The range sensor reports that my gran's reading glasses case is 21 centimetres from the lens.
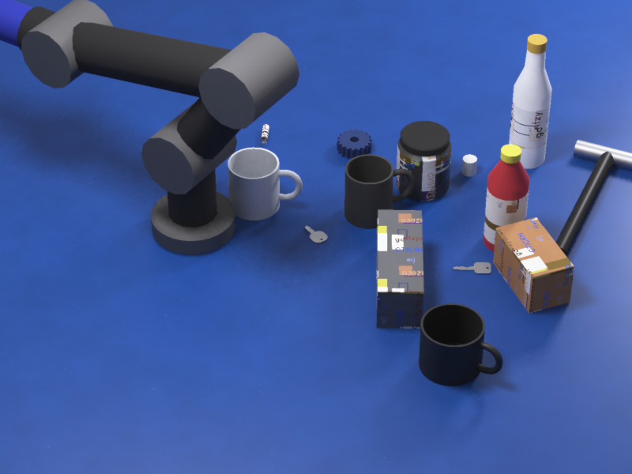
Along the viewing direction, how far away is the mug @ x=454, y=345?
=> 259 centimetres
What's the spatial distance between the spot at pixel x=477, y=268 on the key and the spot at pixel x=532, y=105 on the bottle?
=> 30 centimetres
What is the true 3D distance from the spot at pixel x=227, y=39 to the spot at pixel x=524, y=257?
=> 82 centimetres
